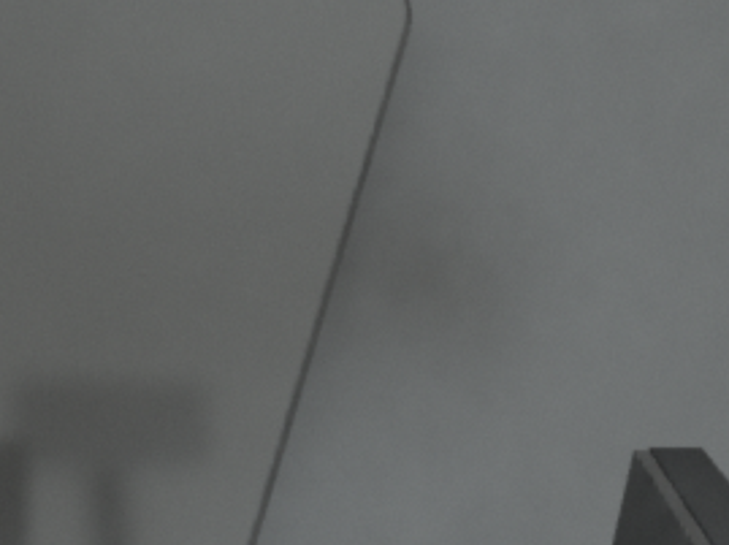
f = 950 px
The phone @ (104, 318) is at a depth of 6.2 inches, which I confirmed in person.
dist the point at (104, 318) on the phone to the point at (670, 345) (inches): 4.2
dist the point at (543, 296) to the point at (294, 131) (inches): 2.3
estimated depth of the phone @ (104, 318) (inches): 6.2
